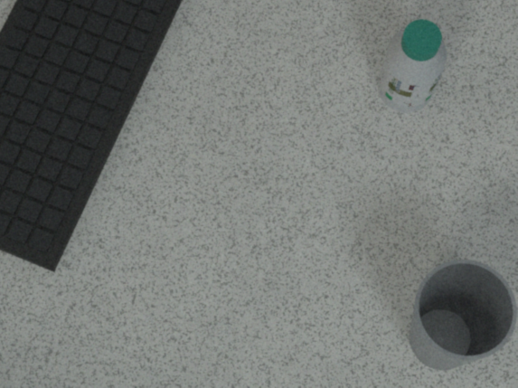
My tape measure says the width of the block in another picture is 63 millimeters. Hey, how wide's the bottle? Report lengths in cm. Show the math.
Depth ~ 98.2 cm
Edges: (385, 56), (440, 74)
Apparent span = sqrt((440 - 385)**2 + (74 - 56)**2) = 58 px
Focal length ~ 1240 px
Physical span = depth * apparent span / focal length = 98.2 * 58 / 1240 = 4.6 cm
